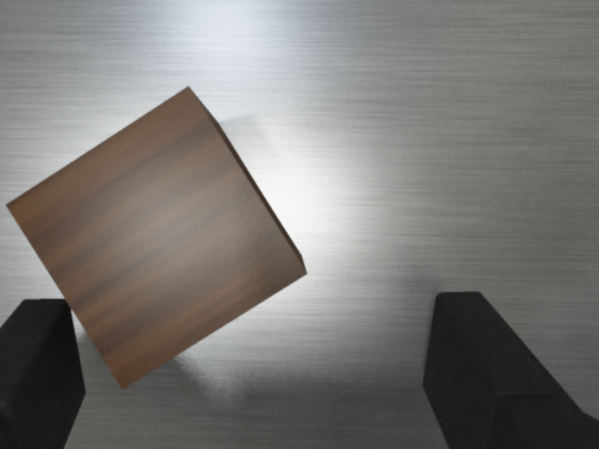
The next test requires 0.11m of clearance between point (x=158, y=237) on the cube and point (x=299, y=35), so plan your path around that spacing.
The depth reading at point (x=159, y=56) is 0.122m.
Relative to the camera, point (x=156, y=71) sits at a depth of 0.122m.
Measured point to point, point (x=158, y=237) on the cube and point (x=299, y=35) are 0.062m apart.
